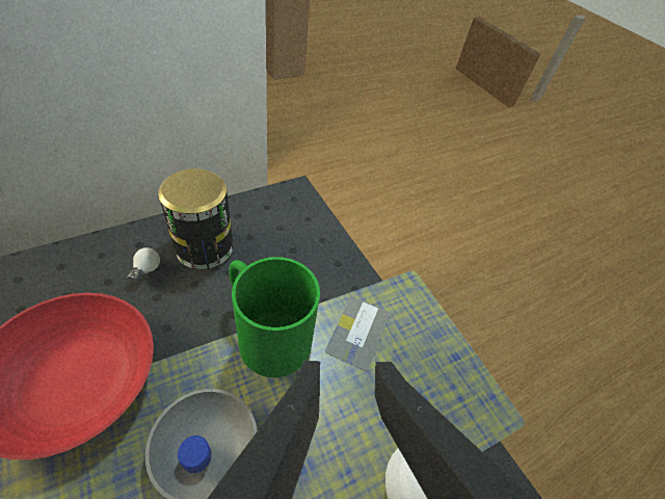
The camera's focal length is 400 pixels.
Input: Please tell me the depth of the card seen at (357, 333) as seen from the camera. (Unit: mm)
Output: 479 mm.
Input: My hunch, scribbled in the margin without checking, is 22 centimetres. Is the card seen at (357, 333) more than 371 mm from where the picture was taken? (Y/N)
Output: Y.
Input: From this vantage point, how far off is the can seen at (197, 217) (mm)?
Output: 438 mm.
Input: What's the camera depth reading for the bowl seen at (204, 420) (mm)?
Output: 394 mm.
